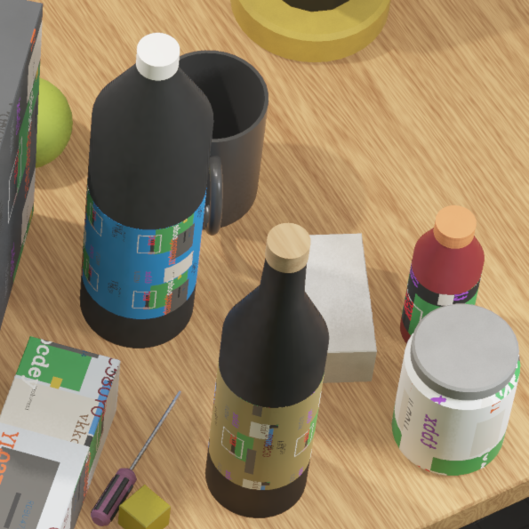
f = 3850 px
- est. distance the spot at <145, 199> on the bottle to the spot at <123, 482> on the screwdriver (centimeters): 22
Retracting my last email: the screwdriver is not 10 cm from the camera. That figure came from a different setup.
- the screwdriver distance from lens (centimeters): 285
